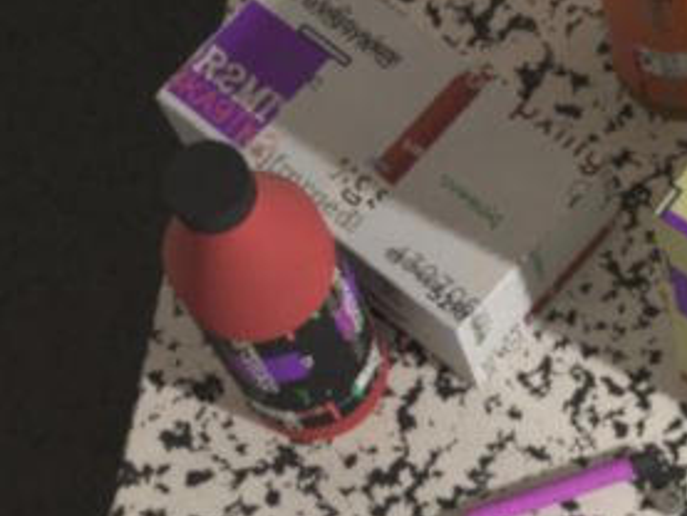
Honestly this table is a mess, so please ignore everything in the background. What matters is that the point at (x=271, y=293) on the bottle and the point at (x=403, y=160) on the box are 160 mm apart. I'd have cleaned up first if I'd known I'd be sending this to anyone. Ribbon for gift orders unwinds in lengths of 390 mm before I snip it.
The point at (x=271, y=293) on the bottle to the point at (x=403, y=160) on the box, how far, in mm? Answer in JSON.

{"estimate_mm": 160}

